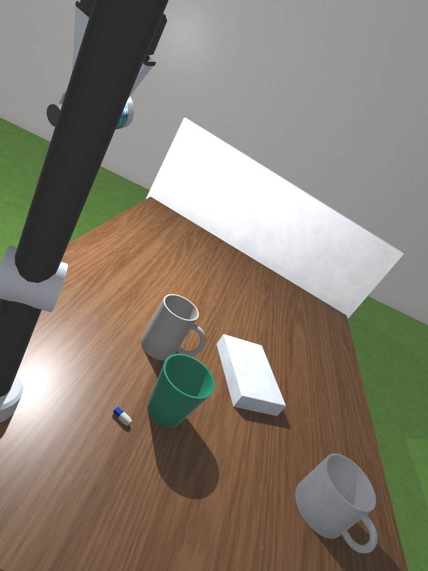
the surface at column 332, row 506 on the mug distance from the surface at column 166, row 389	284 mm.
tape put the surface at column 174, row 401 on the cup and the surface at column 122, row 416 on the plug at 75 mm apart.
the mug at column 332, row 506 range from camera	551 mm.
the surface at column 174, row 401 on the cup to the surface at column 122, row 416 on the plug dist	75 mm.
